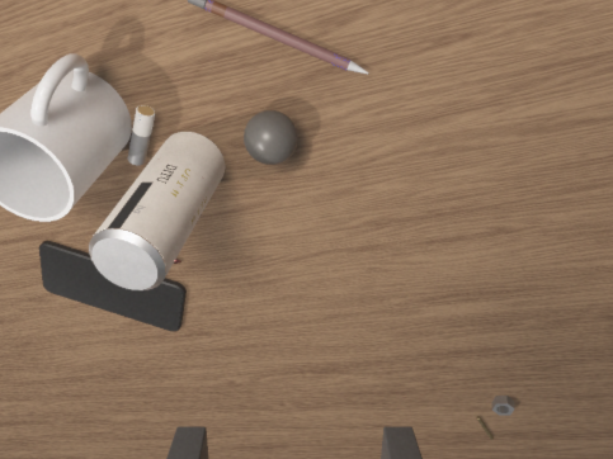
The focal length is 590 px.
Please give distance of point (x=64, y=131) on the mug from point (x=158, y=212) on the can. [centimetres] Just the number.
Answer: 8.9
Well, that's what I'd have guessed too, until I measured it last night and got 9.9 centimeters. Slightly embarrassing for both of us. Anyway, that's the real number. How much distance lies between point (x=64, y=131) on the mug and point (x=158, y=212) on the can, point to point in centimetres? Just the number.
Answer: 9.9
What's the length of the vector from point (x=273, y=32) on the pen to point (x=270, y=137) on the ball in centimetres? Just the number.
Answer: 7.8
